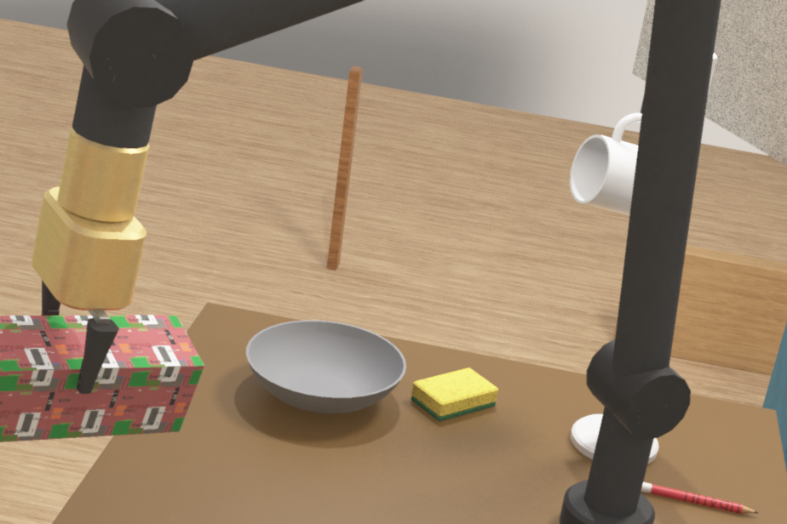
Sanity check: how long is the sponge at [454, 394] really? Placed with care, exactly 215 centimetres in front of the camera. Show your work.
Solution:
Distance ≈ 215.0 cm (given)
Endpoints: (417, 403), (492, 385)
Size in the image = √((492 − 417)² + (403 − 385)²) = 77 px
Focal length ≈ 1370 px
Actual size = distance × size in the image / focal length = 215.0 × 77 / 1370 = 12.1 cm
